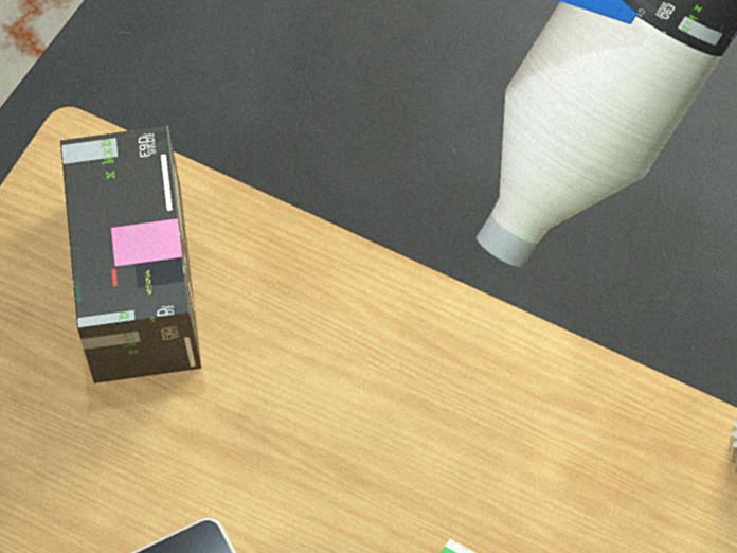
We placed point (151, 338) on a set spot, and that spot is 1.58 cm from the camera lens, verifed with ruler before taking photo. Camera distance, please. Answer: 1.58 cm can't be right. It looks like about 1.58 m.
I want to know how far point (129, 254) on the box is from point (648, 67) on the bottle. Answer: approximately 0.38 m
